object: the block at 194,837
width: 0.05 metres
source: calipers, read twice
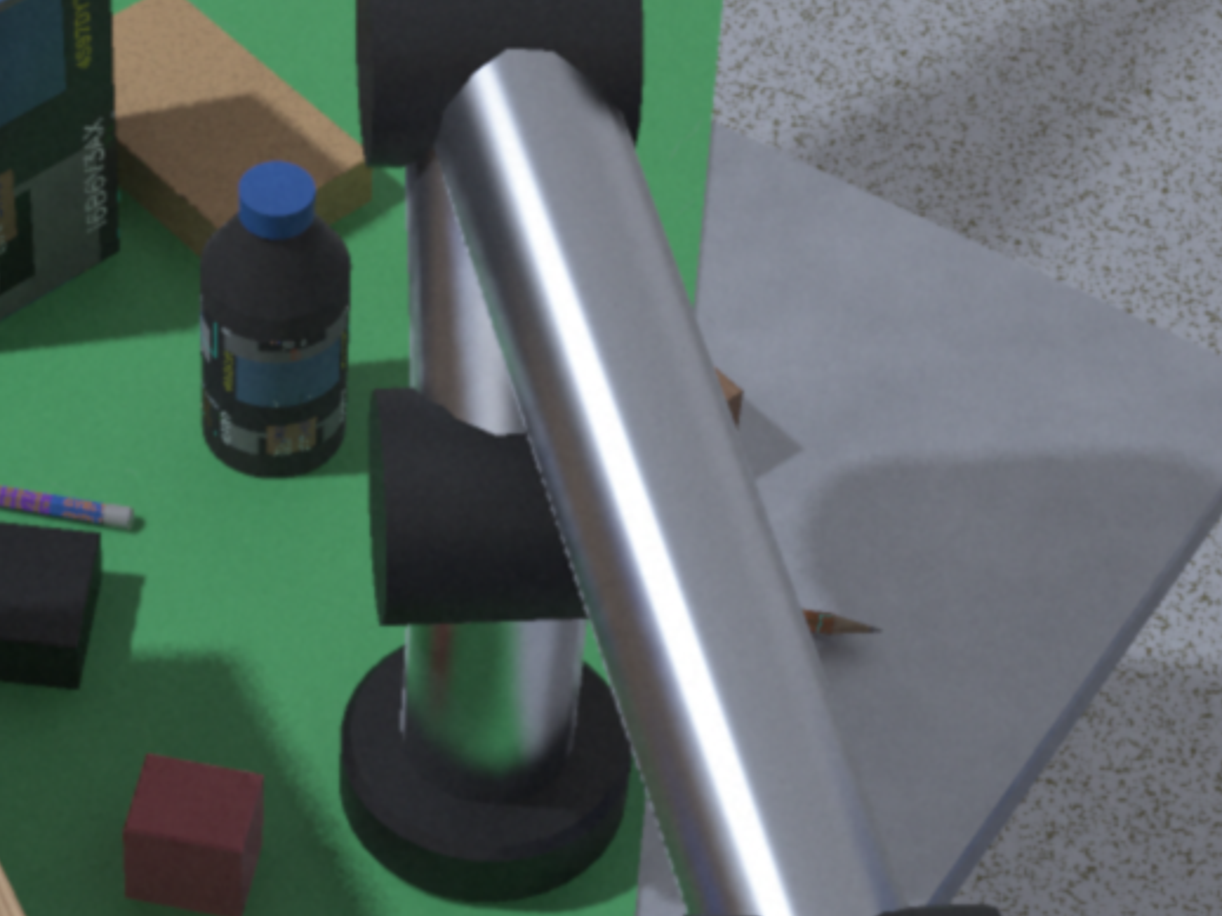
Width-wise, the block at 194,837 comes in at 0.05 metres.
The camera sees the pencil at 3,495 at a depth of 1.51 metres.
